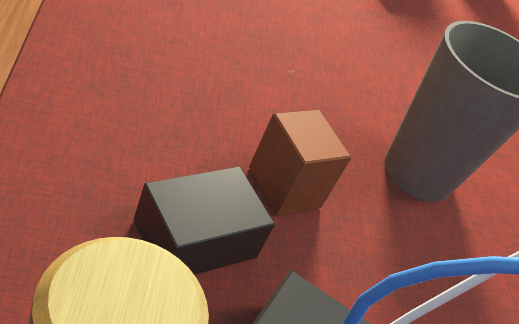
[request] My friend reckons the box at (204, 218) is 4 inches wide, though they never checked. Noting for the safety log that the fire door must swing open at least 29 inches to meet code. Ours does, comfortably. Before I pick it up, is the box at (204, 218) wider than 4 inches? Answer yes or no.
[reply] no
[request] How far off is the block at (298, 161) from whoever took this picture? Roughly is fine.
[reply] 16 inches
